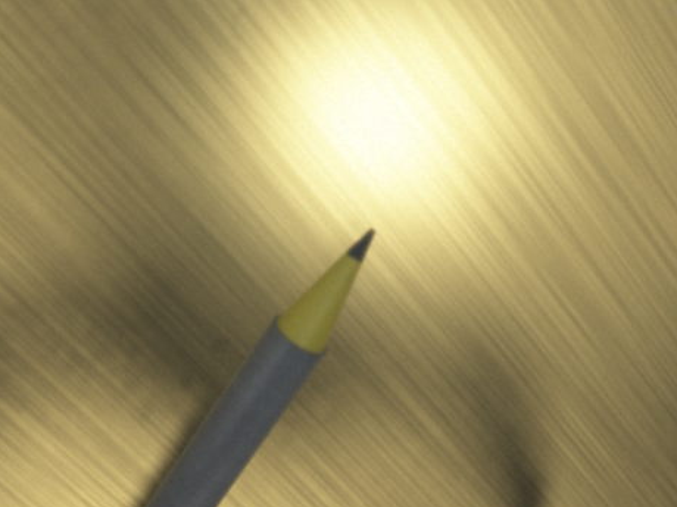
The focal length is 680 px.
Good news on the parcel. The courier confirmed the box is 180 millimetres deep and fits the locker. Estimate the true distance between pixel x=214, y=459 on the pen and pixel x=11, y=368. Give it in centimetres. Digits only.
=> 3
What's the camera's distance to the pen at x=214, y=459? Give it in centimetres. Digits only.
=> 8.8
